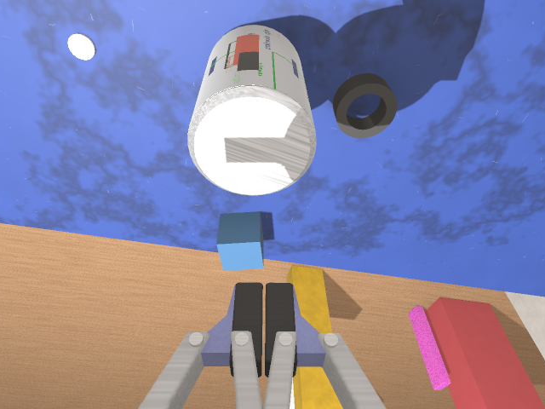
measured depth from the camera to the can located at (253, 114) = 19 centimeters
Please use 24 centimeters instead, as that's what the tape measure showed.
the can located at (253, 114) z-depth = 24 centimeters
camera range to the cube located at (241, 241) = 46 centimeters
